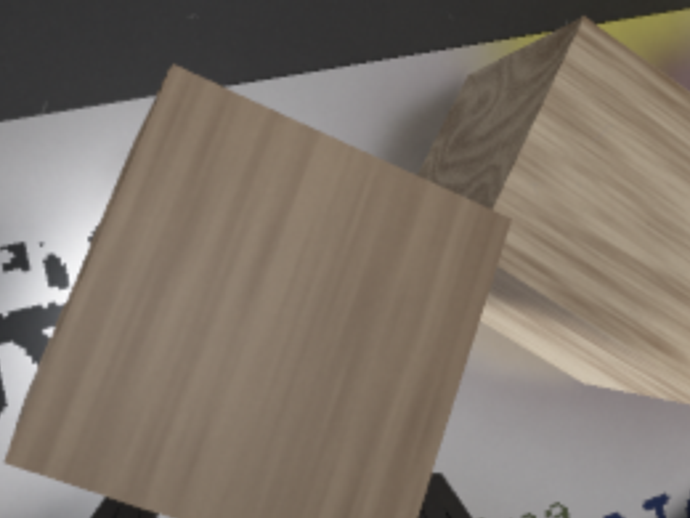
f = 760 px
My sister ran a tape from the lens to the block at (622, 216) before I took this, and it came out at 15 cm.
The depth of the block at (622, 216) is 15 cm.
